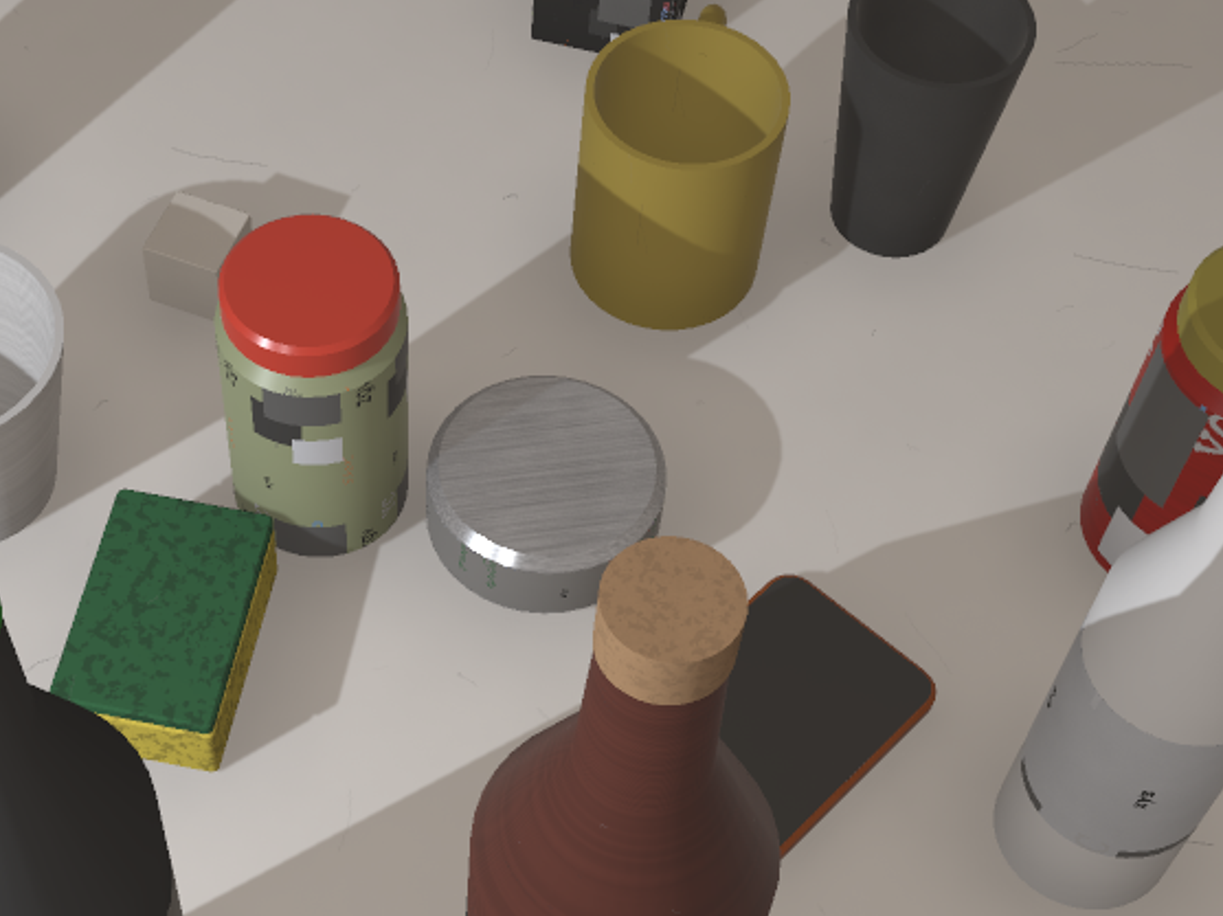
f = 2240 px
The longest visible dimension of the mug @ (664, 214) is 11.2 centimetres.
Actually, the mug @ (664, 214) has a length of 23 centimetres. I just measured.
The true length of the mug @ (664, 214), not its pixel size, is 23 centimetres.
